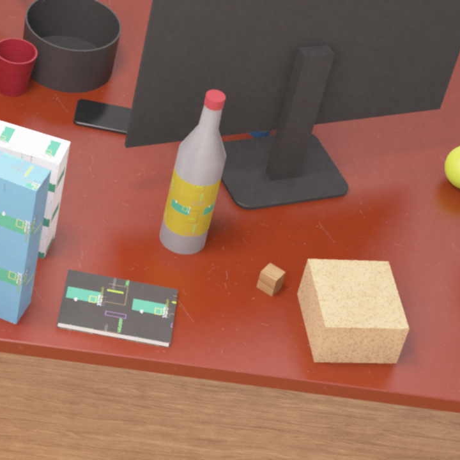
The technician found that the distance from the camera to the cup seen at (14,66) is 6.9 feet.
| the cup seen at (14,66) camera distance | 6.9 feet |
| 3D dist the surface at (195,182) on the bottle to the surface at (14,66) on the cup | 1.1 feet |
